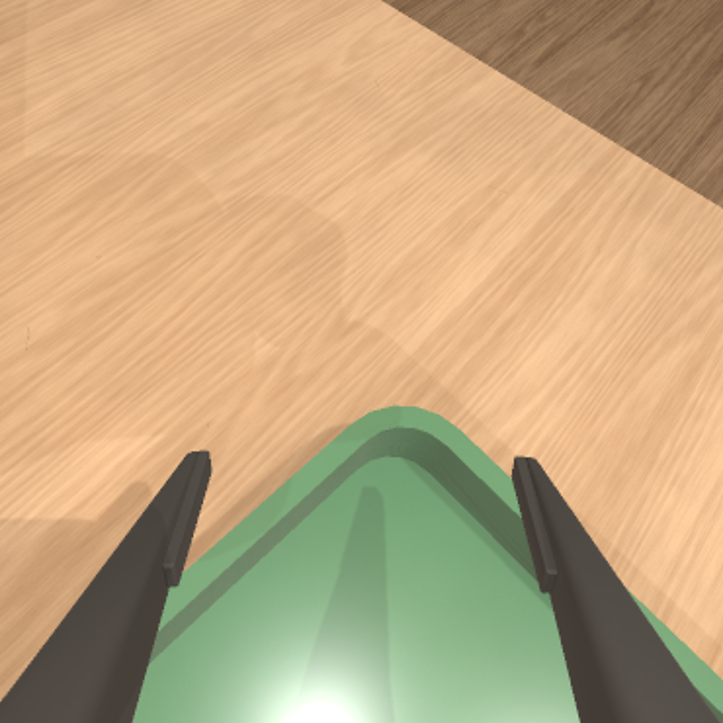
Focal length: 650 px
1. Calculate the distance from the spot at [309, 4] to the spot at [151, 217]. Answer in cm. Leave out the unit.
15.4
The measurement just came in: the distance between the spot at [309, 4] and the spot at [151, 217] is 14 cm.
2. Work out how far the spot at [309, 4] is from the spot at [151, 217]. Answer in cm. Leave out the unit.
14
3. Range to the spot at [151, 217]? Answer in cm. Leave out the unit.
22.4
